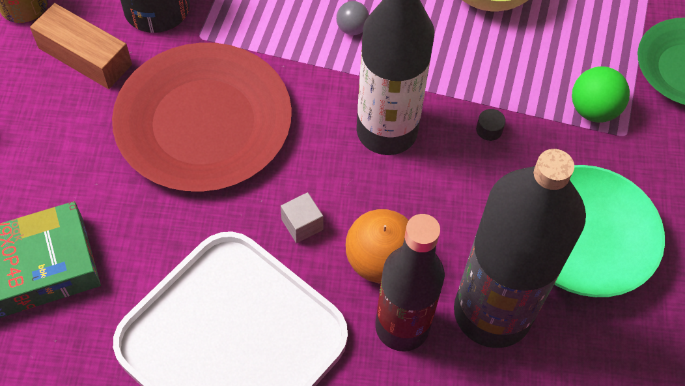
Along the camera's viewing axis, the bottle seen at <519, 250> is 82.8cm out.
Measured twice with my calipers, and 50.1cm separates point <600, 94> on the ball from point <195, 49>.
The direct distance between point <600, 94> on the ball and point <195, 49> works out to 50.1cm.
